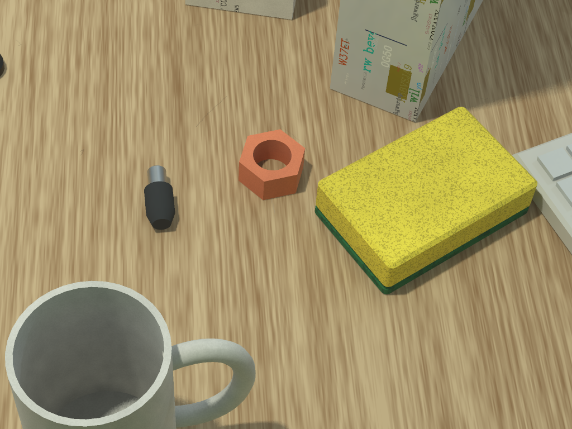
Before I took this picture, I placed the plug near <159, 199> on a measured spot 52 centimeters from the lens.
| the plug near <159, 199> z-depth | 52 centimeters |
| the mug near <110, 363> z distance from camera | 45.9 centimeters |
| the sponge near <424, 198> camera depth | 51.5 centimeters |
